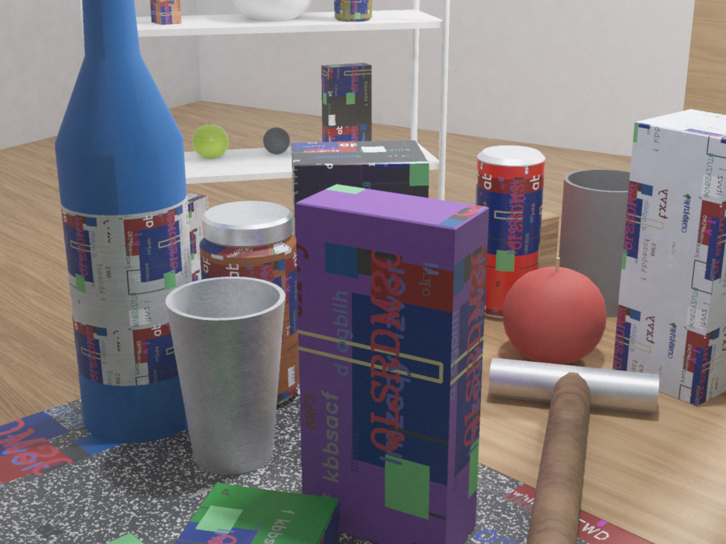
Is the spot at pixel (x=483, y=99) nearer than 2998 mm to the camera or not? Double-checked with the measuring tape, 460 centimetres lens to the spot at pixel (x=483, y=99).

No

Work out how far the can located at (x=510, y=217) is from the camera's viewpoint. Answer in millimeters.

810

